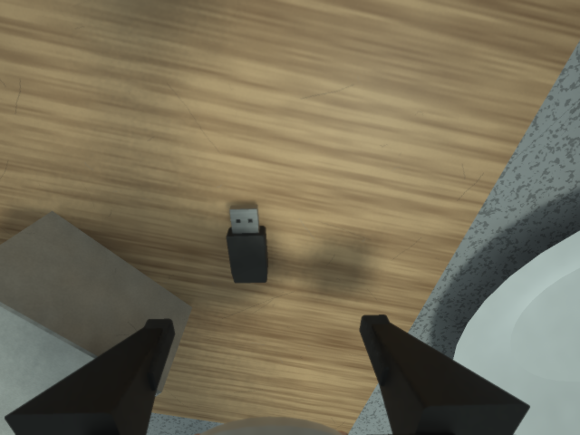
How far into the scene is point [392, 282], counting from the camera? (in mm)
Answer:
155
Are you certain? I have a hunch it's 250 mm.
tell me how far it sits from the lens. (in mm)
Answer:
155
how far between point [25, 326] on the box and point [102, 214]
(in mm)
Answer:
53
